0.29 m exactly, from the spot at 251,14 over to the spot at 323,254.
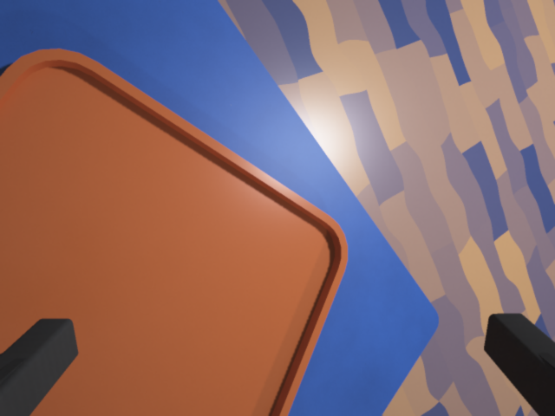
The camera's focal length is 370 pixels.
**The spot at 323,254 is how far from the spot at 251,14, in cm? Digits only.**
29

